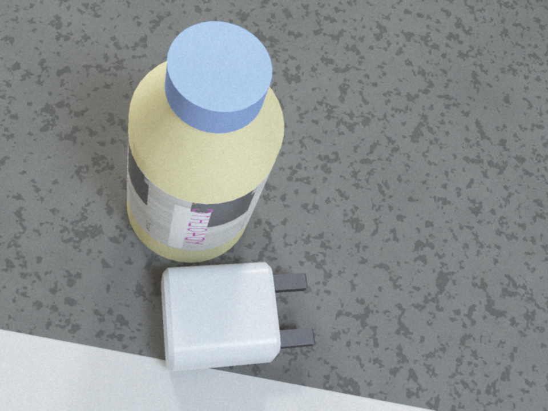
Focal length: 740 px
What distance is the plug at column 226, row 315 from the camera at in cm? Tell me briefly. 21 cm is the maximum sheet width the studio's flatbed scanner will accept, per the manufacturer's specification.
27 cm.
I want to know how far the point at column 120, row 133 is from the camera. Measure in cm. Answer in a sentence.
Its depth is about 31 cm.
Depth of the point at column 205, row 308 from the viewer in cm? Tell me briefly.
Roughly 27 cm from the viewpoint.
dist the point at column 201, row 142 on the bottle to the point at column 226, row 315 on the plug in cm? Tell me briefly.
Close to 8 cm.
